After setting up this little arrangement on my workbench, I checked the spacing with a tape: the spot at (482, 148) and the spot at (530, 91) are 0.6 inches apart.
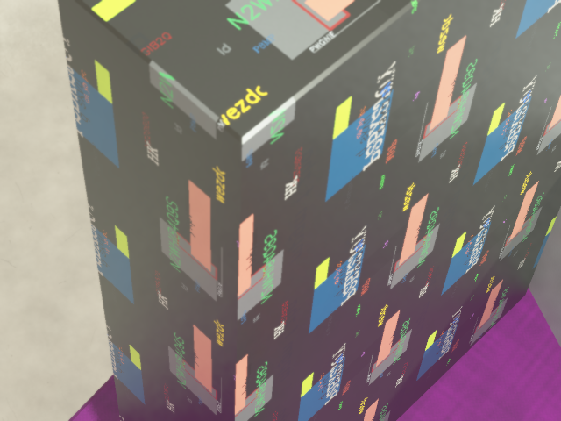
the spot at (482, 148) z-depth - 11.5 inches
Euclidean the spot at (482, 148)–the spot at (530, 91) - 0.6 inches
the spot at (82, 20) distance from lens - 8.4 inches
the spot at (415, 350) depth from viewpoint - 14.4 inches
